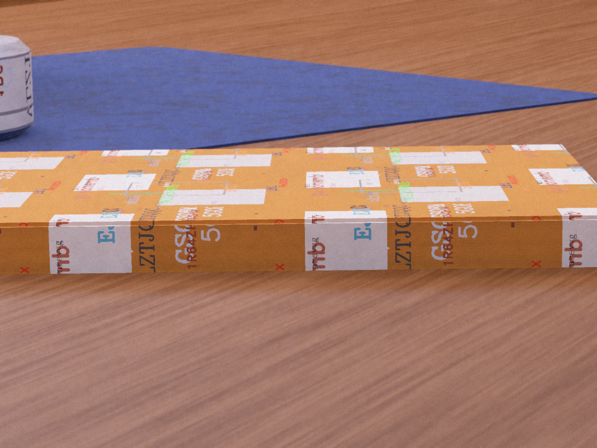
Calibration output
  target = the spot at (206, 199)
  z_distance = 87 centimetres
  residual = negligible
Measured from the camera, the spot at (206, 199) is 87 centimetres away.
